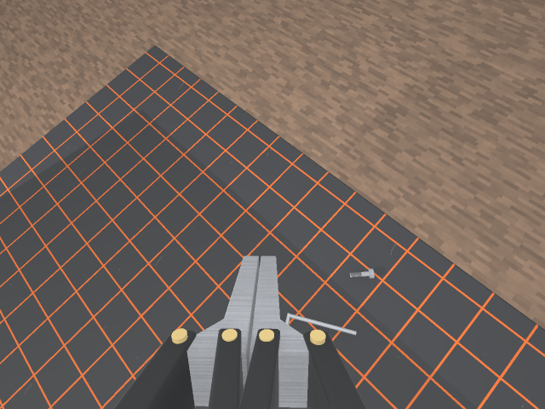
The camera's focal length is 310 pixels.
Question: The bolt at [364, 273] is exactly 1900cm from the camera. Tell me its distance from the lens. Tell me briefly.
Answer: It looks closer to 38cm, so I'd double-check that 1900cm.

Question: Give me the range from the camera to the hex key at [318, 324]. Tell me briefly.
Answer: The depth is 37.1cm.

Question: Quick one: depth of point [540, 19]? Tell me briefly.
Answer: 154cm.

